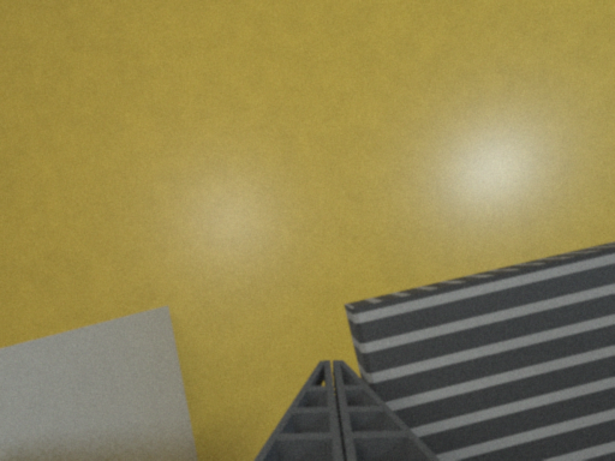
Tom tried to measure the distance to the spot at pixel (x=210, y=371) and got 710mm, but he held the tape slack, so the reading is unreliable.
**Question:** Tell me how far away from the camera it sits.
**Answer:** approximately 1080mm

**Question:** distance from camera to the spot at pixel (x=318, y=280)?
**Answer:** approximately 1116mm

